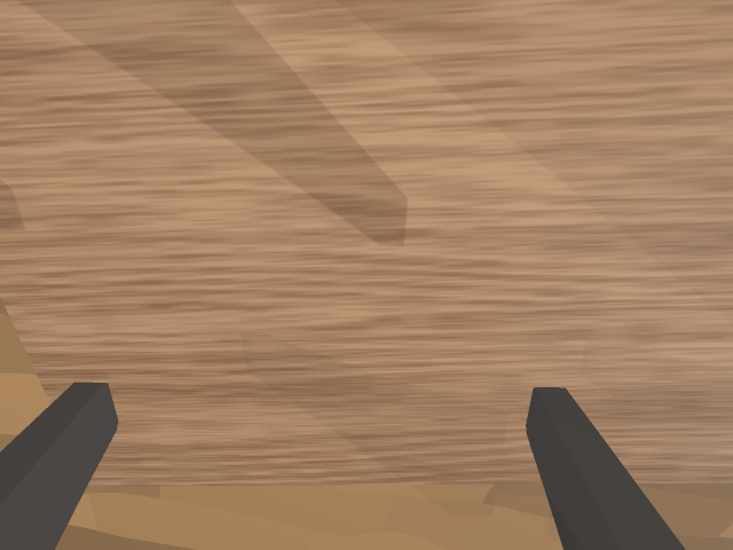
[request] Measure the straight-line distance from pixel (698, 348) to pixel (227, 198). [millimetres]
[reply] 147 millimetres
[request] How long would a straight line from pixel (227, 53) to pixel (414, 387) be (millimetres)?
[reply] 112 millimetres
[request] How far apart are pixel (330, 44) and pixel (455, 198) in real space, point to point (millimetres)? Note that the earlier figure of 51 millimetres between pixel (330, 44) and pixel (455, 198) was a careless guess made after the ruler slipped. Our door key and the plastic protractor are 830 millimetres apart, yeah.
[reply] 49 millimetres
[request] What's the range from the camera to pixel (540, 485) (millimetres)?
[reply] 191 millimetres
